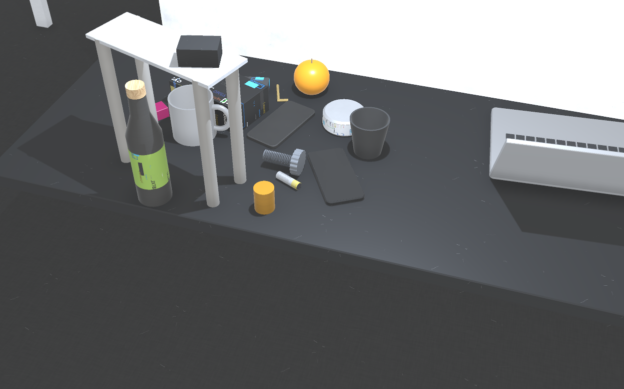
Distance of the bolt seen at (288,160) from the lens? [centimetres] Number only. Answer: 129.5
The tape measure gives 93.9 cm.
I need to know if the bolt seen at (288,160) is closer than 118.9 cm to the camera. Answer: yes
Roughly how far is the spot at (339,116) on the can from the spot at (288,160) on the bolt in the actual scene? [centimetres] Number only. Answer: 11.6
